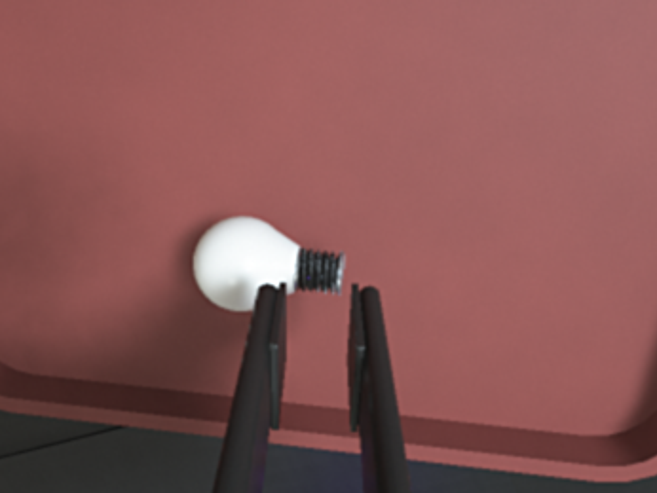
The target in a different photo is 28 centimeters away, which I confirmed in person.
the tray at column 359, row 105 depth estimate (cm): 15.1
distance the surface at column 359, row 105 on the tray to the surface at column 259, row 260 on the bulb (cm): 5.5
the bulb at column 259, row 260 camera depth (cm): 14.6
